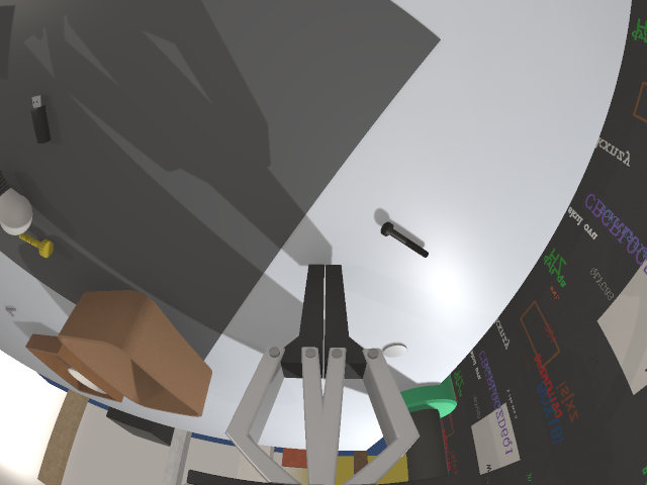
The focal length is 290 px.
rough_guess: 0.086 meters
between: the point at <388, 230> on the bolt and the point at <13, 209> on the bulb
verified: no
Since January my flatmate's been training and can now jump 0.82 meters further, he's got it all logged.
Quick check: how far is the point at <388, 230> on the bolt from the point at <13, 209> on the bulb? 0.253 meters
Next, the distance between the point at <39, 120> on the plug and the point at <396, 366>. 0.333 meters
